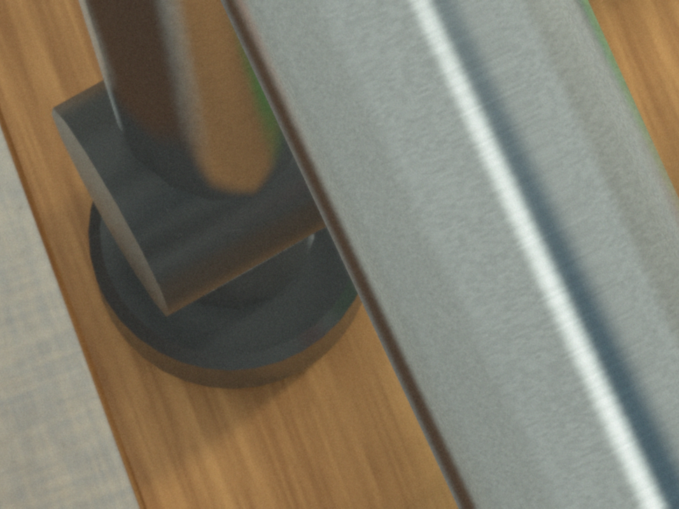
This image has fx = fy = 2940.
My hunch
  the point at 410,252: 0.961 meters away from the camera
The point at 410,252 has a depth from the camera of 0.446 meters.
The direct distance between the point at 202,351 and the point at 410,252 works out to 0.475 meters.
